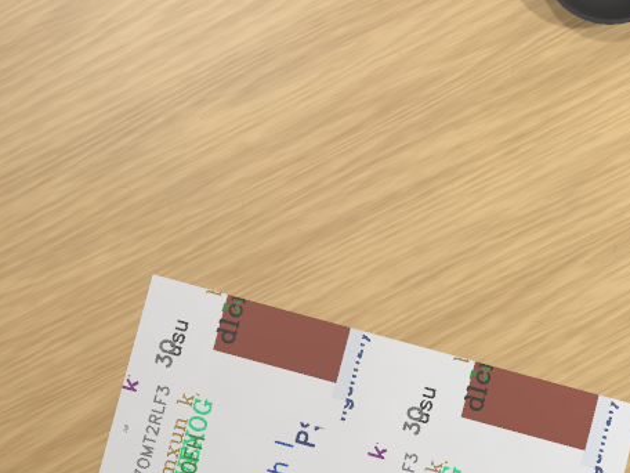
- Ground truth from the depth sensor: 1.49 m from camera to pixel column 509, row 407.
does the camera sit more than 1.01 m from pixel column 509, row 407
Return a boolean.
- true
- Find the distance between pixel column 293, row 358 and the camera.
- 1.49 m
